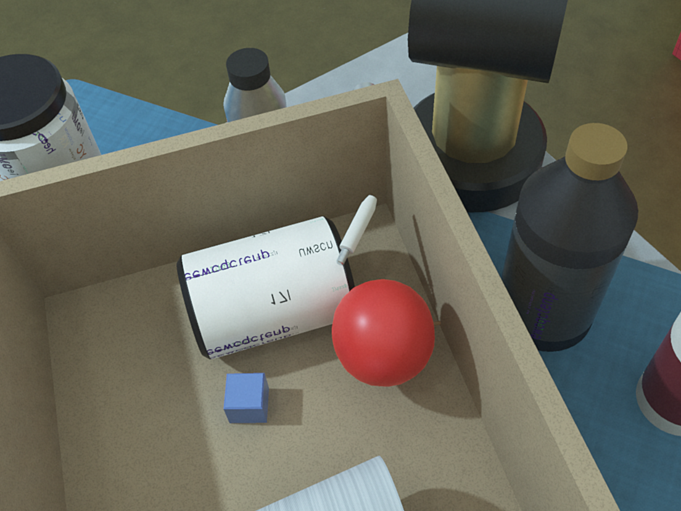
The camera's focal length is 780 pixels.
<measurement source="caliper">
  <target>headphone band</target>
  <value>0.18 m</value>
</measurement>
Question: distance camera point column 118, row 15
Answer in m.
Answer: Depth: 2.056 m.

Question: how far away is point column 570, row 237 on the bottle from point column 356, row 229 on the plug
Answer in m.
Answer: Somewhere around 0.137 m.

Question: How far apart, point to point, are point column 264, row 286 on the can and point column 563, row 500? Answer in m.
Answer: Close to 0.22 m.

